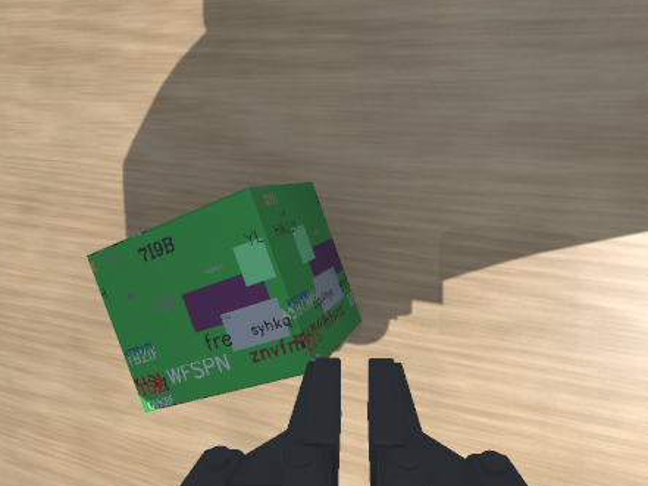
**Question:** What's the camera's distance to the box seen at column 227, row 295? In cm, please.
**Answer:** 13.8 cm

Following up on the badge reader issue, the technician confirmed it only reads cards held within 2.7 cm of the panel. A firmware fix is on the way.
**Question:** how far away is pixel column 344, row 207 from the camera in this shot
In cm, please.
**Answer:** 17.2 cm

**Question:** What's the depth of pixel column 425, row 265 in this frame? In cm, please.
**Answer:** 16.5 cm

